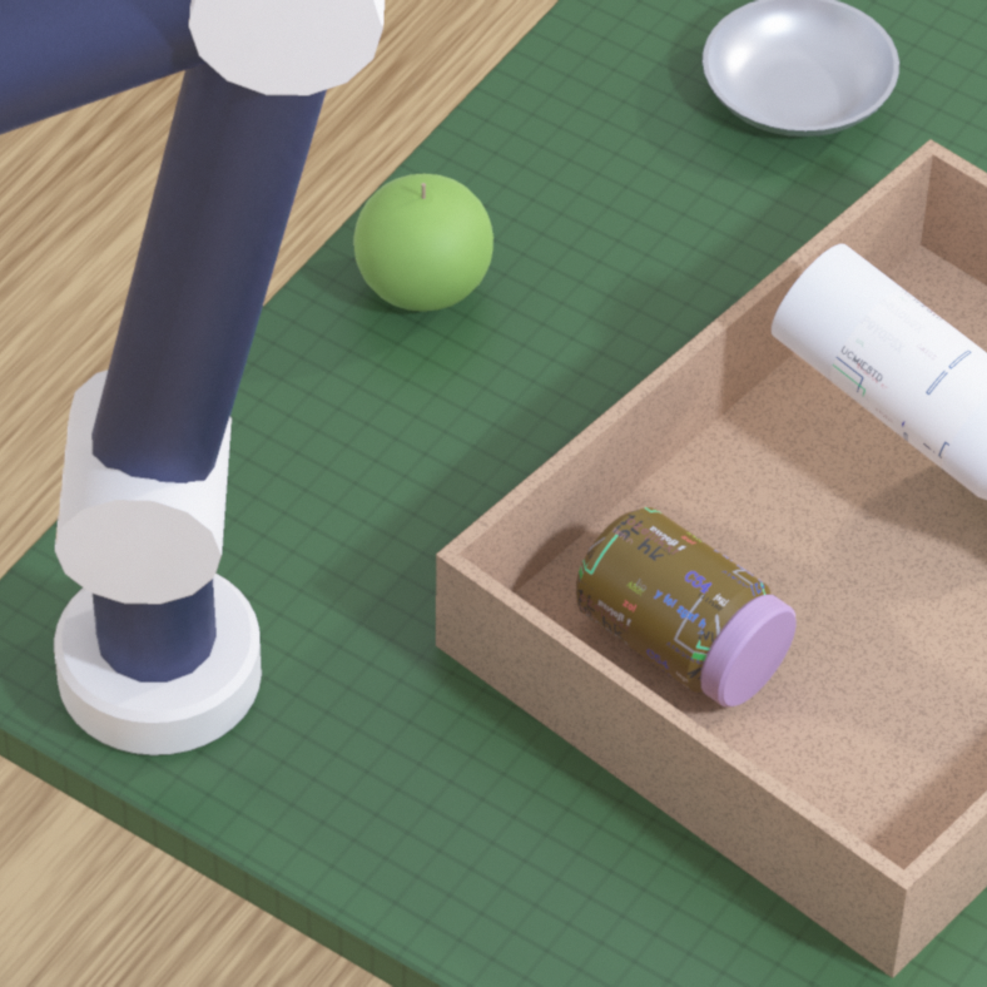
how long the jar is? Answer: 0.11 meters
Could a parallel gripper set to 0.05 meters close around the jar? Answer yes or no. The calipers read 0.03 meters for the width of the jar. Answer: Yes
